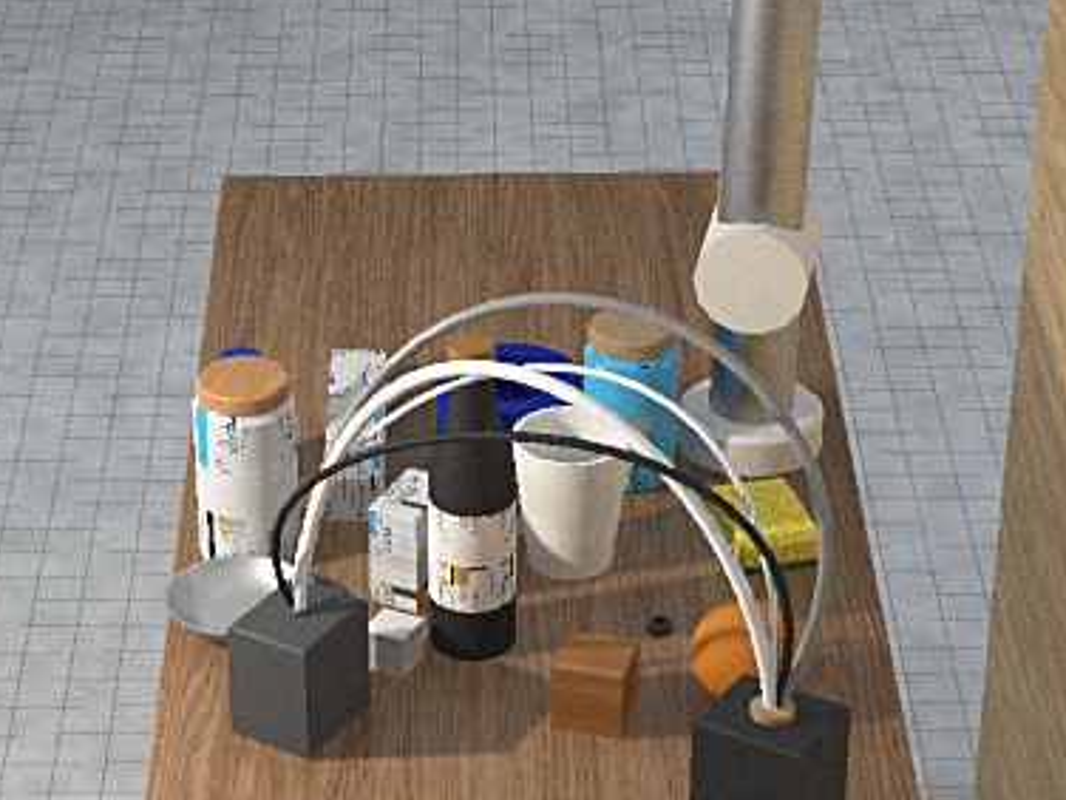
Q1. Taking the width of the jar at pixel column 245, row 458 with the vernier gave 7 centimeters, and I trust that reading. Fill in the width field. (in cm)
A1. 7 centimeters

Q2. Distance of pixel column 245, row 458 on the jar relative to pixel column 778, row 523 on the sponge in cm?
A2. 38 centimeters

